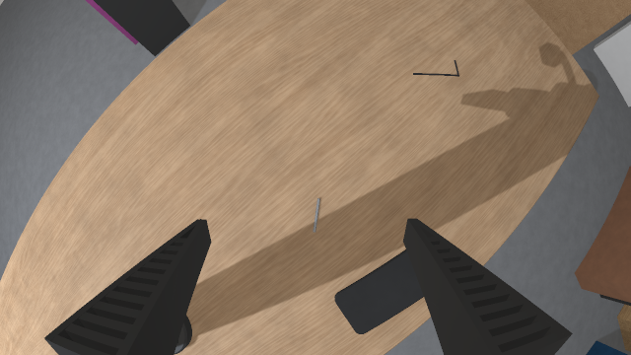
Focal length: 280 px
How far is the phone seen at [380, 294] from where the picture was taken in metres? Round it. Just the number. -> 0.34
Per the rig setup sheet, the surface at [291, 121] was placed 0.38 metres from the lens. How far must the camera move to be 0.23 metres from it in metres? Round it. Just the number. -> 0.15
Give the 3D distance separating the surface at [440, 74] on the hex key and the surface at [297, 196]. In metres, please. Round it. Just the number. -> 0.27
